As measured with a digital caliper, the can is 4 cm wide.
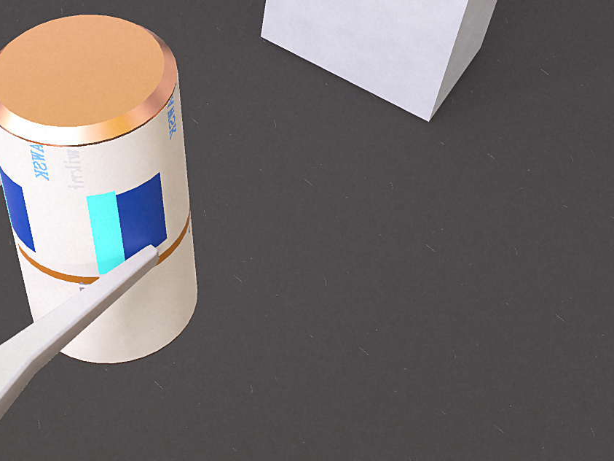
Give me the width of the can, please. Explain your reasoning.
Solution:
Real size = 4.0 cm, as given
So the width is 4.0 cm.
